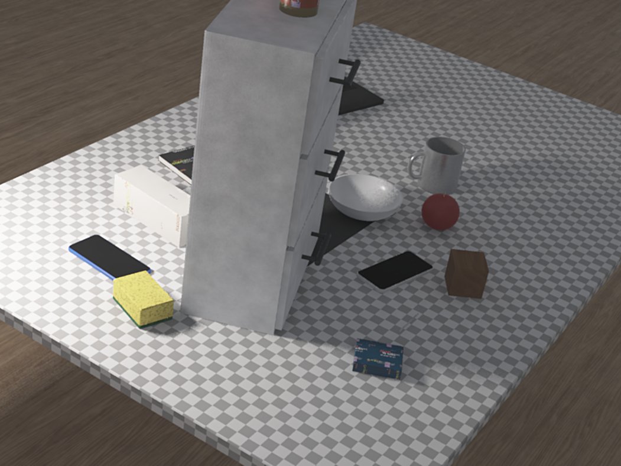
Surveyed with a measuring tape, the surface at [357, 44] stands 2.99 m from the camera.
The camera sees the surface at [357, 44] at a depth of 2.99 m.
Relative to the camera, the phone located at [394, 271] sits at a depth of 2.02 m.
